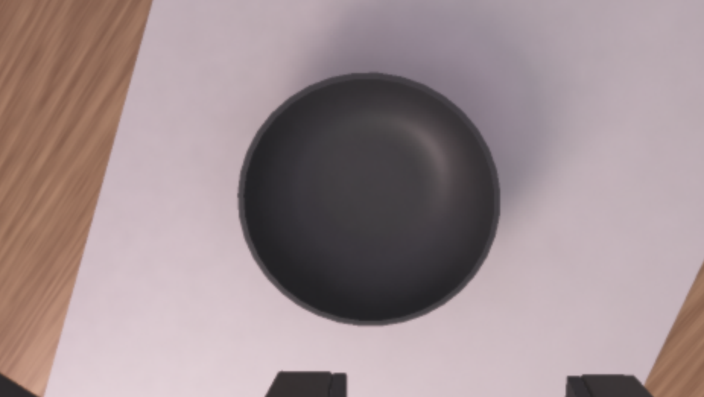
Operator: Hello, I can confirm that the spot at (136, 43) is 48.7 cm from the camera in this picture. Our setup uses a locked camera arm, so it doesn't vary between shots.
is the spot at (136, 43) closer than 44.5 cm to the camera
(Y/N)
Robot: N
